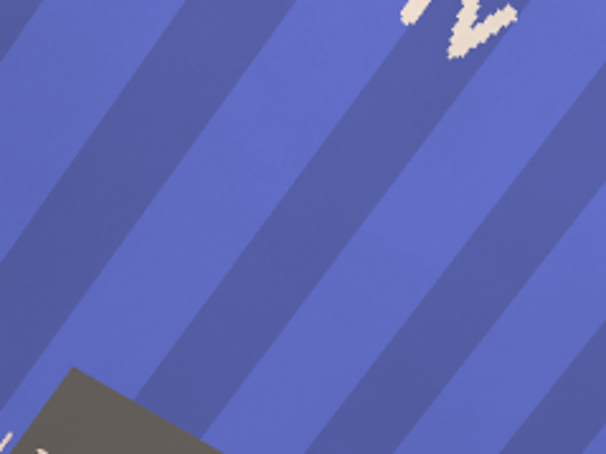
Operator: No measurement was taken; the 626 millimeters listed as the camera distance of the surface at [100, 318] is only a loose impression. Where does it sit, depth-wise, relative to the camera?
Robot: About 183 millimeters
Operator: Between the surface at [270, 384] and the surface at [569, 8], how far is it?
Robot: About 76 millimeters
